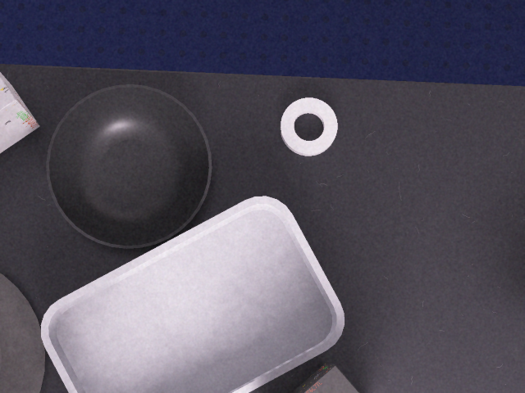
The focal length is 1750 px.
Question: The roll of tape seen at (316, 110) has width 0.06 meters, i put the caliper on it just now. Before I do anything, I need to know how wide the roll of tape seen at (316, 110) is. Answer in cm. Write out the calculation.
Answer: Physical span ≈ 6.0 cm (as stated)
Answer: 6.0 cm
